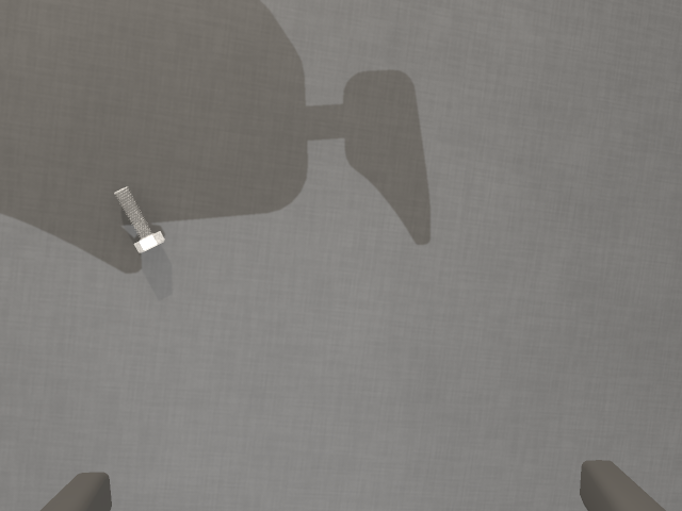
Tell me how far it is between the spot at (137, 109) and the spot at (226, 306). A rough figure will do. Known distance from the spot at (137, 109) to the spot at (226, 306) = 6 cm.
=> 6 cm
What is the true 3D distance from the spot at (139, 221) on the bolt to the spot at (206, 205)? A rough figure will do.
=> around 2 cm
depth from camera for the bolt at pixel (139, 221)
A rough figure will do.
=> around 18 cm
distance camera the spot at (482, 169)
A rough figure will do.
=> around 20 cm
